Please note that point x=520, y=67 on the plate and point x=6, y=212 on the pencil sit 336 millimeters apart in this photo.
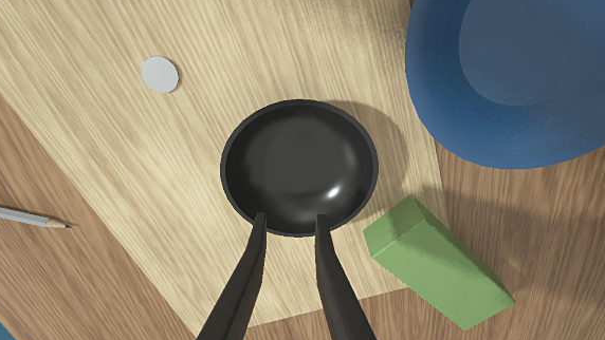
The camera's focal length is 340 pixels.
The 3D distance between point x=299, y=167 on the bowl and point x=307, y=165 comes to 5 millimeters.
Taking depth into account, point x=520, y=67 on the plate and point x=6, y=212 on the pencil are 336 millimeters apart.
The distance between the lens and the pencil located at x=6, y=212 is 224 millimeters.
